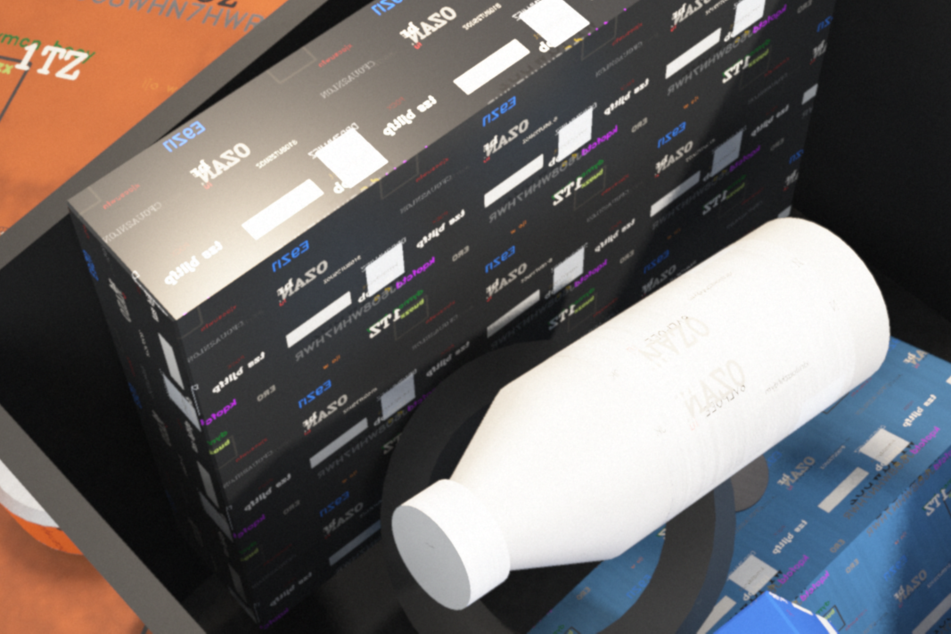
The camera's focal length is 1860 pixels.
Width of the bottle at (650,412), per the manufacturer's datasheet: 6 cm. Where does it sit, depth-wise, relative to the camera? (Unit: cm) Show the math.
True span: about 6.0 cm, as given
Edge pixels: (583, 337), (693, 502)
Span in pixels = sqrt((693 - 583)^2 + (502 - 337)^2) = 198 px
Depth = focal length * true span / span in pixels = 1860 * 6.0 / 198 = 56.4 cm
